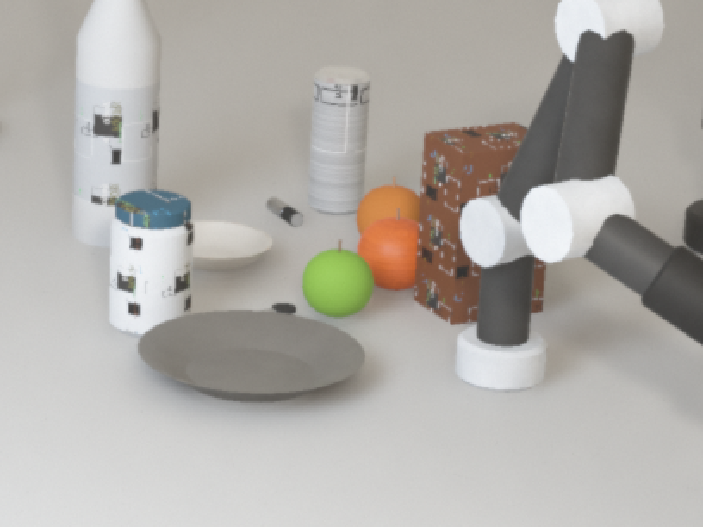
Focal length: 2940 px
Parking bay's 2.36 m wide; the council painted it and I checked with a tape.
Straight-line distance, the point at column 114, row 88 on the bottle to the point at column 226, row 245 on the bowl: 0.18 m.
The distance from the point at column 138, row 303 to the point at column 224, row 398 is 0.15 m.
